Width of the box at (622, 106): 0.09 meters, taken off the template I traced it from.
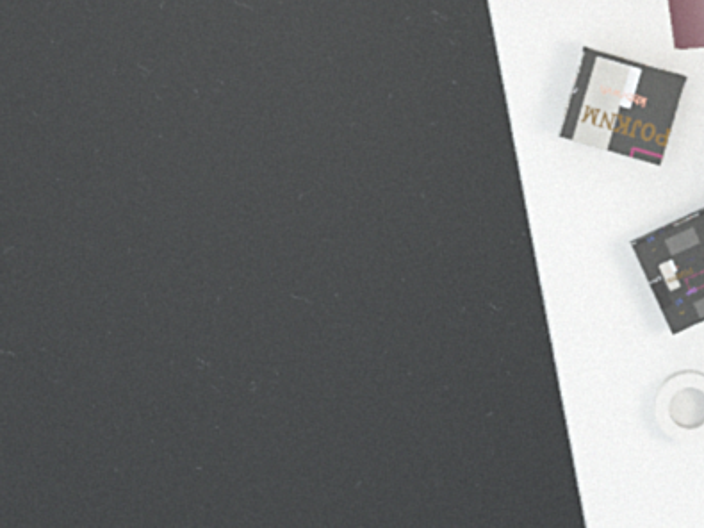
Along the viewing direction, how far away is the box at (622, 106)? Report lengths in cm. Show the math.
Physical span = 9.0 cm (as stated)
Edges: (571, 91), (672, 120)
Span in the image = sqrt((672 - 571)^2 + (120 - 91)^2) = 105 px
Focal length: about 2430 px
Distance = focal length * physical span / span in the image = 2430 * 9.0 / 105 = 208.3 cm
